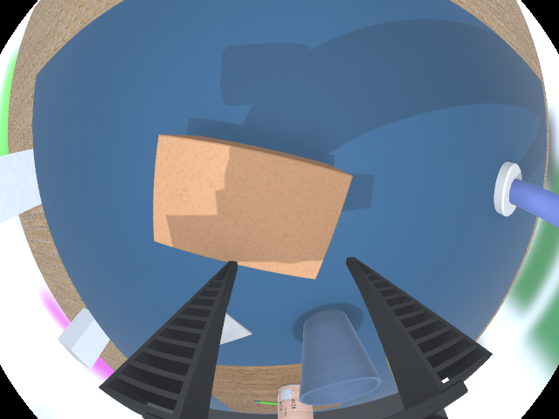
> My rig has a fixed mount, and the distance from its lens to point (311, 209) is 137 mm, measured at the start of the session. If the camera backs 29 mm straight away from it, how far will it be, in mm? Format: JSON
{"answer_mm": 166}
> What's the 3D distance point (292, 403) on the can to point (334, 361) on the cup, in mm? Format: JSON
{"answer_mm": 331}
